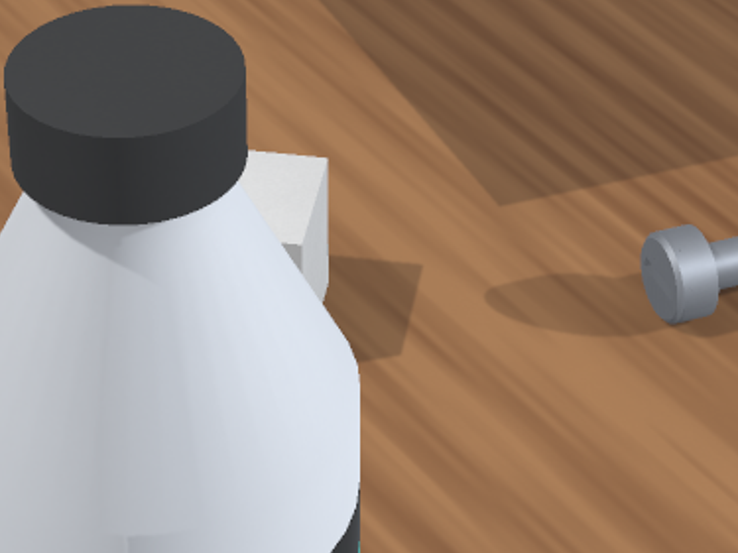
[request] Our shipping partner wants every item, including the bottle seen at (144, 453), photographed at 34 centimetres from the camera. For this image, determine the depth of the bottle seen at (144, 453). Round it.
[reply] About 36 centimetres
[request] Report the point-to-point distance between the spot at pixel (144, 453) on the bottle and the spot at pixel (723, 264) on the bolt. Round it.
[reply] About 24 centimetres
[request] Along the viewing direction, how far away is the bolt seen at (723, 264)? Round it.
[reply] About 58 centimetres
